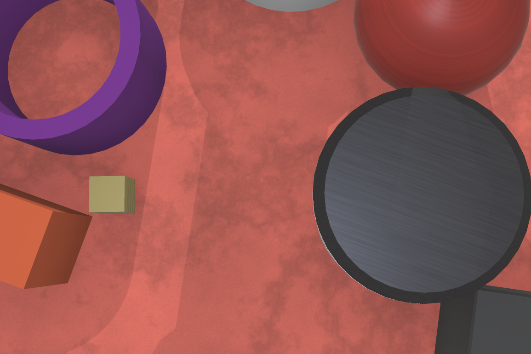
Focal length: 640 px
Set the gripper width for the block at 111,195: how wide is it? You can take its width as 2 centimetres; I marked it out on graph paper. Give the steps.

Physical size = 2.0 cm (as stated)
So the width is 2.0 cm.
